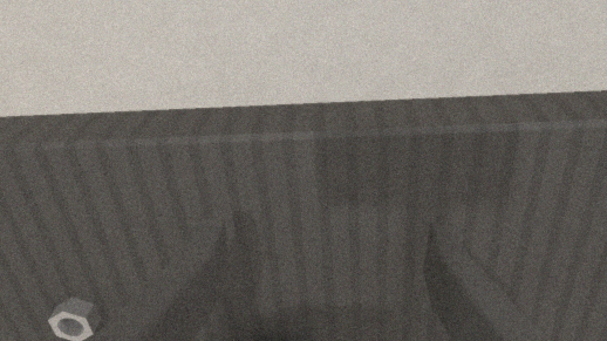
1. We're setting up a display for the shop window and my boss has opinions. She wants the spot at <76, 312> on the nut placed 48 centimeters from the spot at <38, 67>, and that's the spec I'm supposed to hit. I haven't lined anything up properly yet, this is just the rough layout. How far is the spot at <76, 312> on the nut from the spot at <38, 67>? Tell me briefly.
Straight line: 111.6 centimeters.
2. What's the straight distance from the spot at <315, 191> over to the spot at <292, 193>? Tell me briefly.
Looks like 0.9 centimeters.
